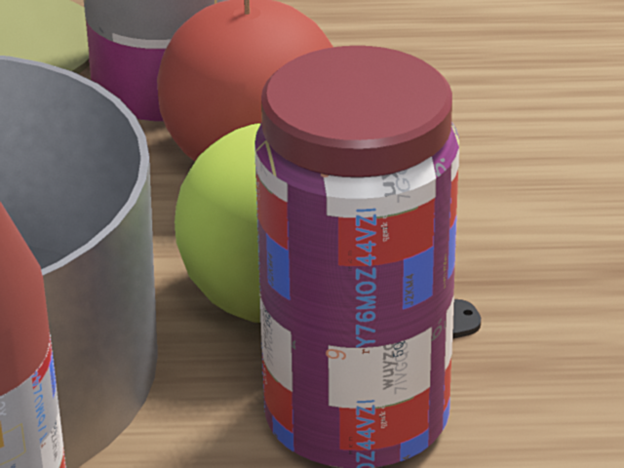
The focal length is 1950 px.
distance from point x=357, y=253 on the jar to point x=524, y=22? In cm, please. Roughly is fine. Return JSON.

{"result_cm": 37}

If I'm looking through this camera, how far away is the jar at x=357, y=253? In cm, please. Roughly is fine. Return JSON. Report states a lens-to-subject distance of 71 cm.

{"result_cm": 71}

